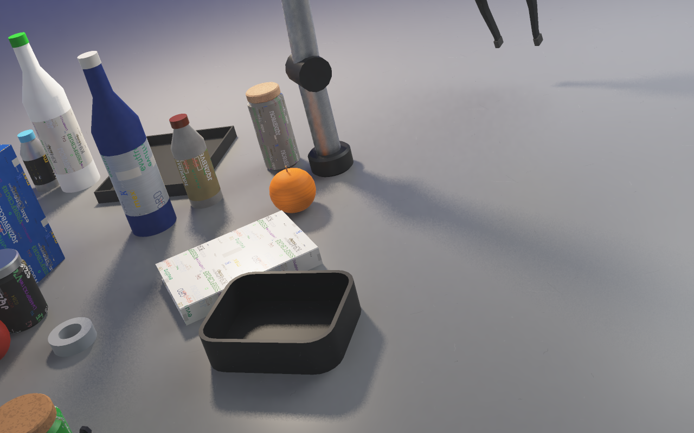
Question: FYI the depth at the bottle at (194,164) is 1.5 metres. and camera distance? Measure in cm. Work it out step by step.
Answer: Distance ≈ 150.0 cm, as given
Answer: 150.0 cm
